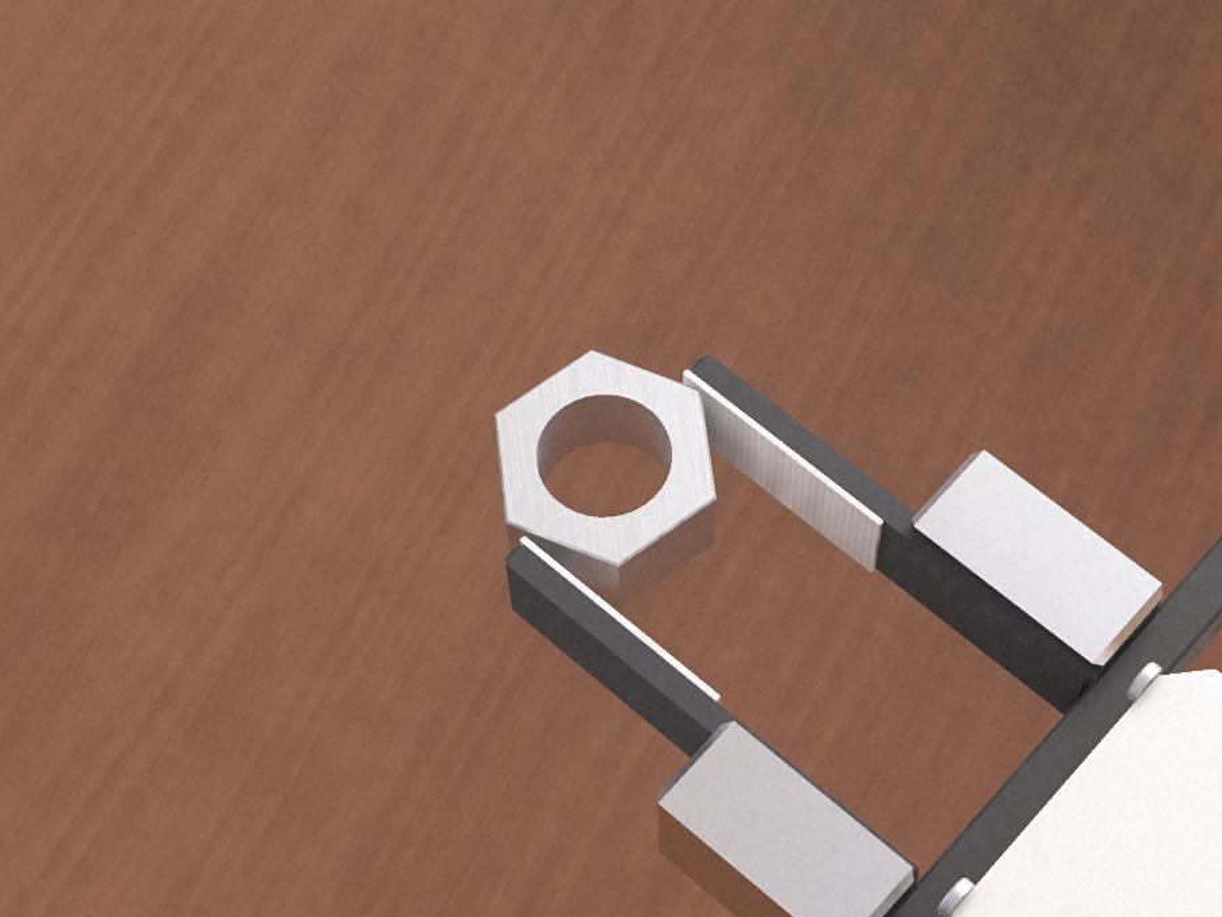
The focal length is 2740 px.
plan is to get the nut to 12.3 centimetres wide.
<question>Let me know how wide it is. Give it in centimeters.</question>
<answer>about 2.6 centimetres</answer>
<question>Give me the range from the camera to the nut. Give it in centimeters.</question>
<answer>about 34.3 centimetres</answer>
